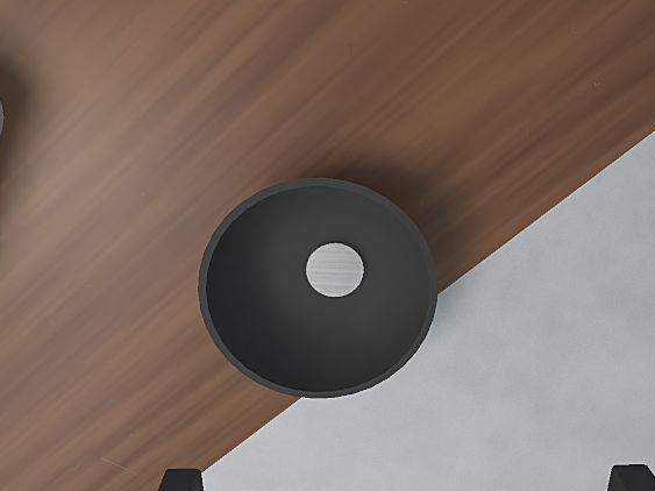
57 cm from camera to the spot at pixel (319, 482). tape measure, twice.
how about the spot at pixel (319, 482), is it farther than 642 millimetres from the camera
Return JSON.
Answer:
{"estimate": false}
